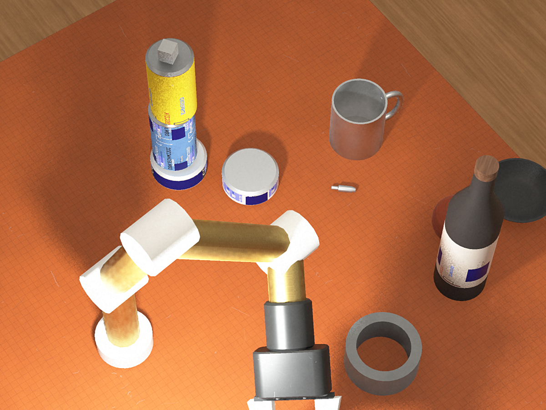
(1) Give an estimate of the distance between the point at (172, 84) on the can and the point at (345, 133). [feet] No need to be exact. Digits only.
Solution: 1
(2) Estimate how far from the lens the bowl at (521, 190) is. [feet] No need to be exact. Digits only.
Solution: 7
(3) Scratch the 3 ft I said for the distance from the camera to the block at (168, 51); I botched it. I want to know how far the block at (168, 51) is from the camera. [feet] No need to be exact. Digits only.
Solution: 6
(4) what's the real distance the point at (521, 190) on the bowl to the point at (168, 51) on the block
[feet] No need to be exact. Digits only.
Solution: 2
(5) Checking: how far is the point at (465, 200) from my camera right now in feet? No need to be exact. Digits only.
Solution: 6
